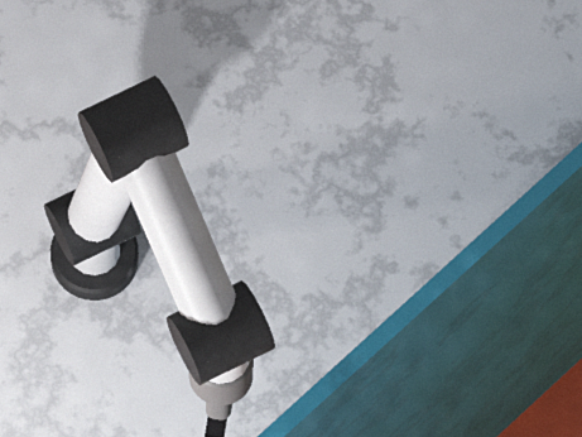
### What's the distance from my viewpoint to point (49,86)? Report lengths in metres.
roughly 4.94 meters

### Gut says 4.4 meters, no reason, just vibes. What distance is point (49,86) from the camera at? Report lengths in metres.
roughly 4.94 meters

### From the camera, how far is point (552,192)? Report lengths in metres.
roughly 4.54 meters

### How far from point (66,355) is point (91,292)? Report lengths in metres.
roughly 0.08 meters

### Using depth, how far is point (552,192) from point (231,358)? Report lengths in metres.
roughly 0.51 meters

